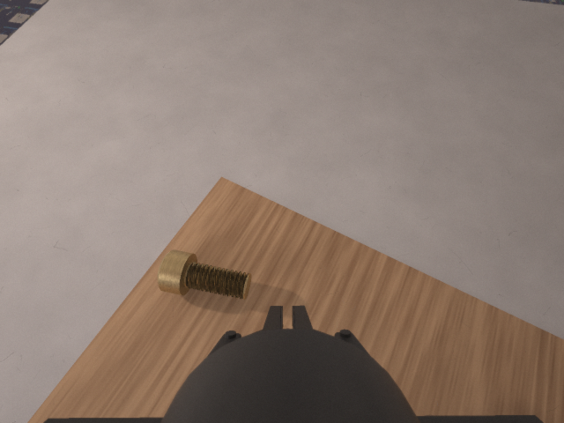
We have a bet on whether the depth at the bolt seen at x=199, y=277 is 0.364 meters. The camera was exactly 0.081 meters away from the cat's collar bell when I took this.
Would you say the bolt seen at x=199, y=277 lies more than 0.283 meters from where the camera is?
no
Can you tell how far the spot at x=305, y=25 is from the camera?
0.41 meters
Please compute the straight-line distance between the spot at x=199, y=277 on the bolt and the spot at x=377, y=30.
0.396 meters
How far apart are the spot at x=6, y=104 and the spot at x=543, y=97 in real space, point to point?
0.601 meters
